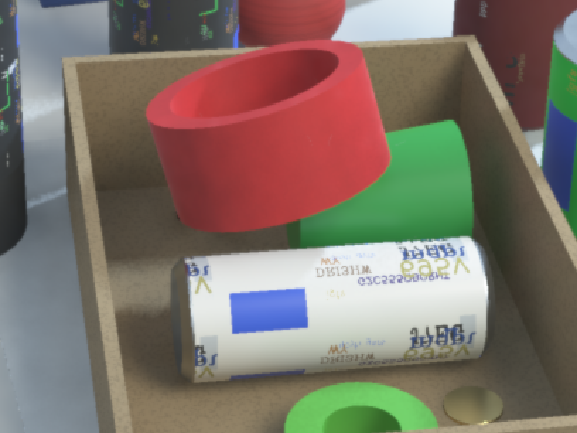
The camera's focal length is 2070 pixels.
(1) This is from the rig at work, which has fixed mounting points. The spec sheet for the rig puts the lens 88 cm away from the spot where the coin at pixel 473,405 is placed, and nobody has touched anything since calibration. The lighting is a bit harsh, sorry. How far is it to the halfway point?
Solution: 44 cm
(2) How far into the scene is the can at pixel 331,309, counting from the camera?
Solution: 86.8 cm
